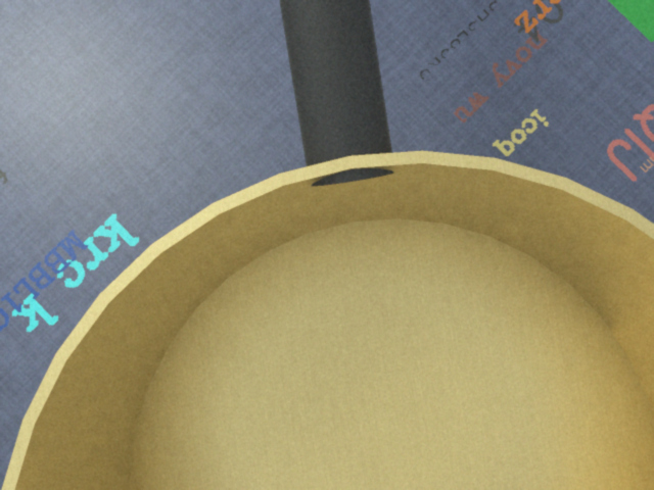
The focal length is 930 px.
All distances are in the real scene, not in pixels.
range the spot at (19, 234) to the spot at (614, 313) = 21 centimeters
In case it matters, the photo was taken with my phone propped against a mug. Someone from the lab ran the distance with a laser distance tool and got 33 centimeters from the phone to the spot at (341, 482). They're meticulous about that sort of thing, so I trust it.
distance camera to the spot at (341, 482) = 33 centimeters
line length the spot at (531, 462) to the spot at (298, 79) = 17 centimeters
